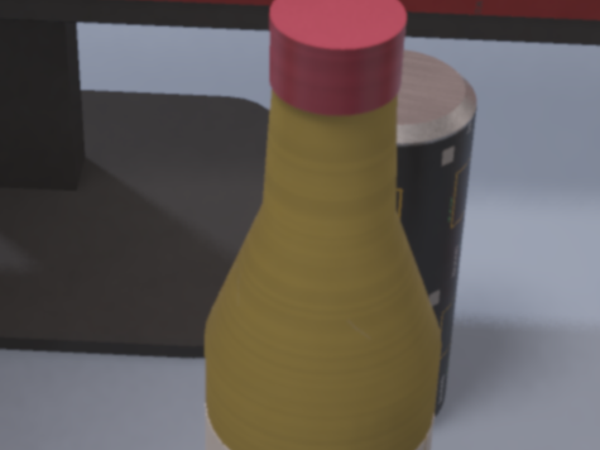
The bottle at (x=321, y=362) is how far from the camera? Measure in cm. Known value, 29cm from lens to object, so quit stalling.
29cm.
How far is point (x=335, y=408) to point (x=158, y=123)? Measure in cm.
Approx. 25.9cm.
